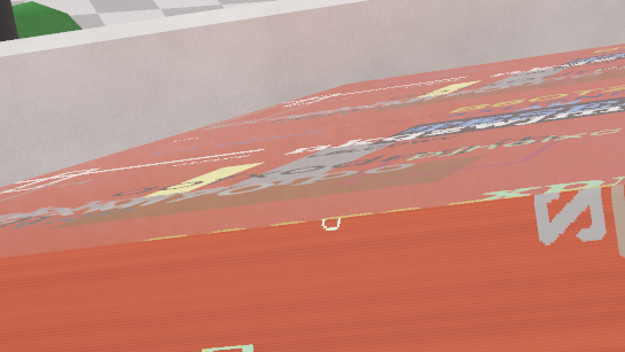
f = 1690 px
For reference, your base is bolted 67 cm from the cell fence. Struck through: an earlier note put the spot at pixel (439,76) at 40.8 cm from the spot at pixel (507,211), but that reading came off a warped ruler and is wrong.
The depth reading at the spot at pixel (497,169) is 22 cm.
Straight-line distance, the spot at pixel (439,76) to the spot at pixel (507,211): 28.8 cm.
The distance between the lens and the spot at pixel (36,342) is 21.3 cm.
